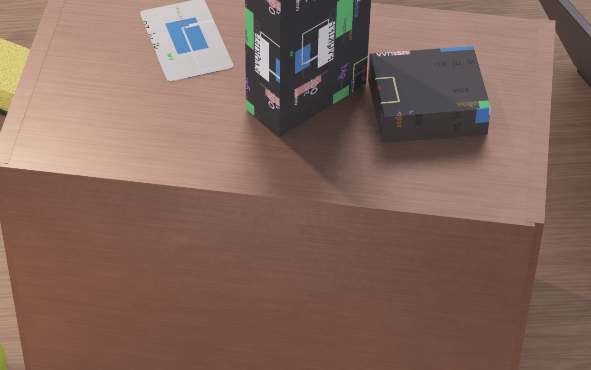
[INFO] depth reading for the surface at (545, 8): 1.7 meters
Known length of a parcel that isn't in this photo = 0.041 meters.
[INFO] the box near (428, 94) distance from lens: 1.28 meters
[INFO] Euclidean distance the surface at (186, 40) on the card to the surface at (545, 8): 0.47 meters
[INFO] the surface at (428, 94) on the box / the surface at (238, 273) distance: 0.2 meters
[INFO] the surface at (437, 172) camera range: 1.27 meters
